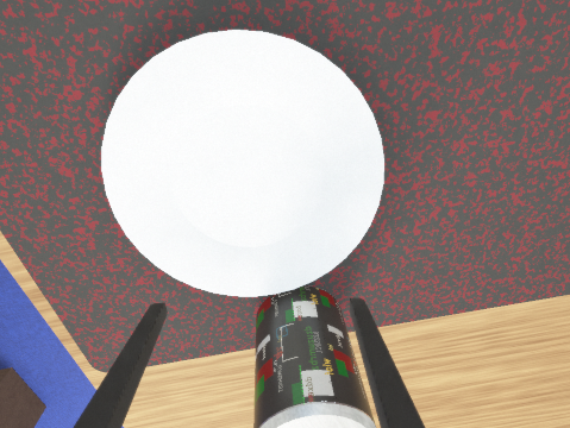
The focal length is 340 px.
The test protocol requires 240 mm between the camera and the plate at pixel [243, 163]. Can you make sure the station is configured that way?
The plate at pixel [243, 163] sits 223 mm from the camera.
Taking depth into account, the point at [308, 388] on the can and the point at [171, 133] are 173 mm apart.
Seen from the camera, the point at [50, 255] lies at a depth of 249 mm.
